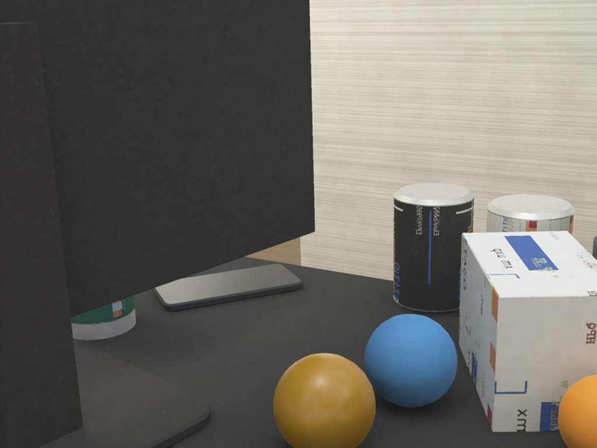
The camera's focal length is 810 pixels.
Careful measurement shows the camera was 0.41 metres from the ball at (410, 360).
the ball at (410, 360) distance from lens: 0.41 metres
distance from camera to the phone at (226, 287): 0.6 metres
